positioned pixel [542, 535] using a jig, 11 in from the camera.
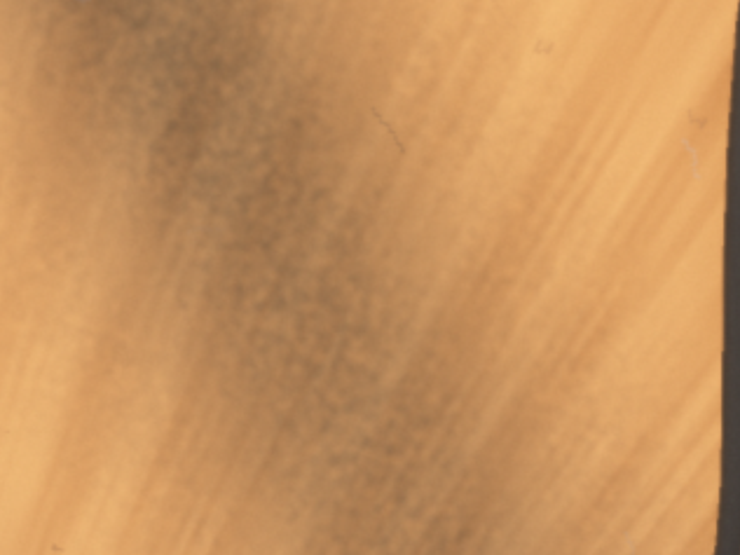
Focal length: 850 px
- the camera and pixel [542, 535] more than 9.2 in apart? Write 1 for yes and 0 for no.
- 1
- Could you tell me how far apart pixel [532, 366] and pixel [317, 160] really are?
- roughly 3.5 in
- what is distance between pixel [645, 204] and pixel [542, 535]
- roughly 4.7 in
